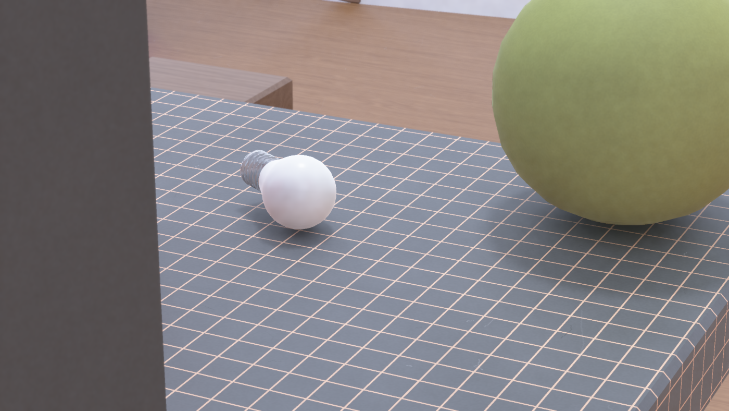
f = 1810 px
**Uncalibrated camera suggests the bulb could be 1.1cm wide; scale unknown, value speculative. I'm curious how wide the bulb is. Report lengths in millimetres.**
21

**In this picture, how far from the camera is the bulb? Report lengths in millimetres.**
538

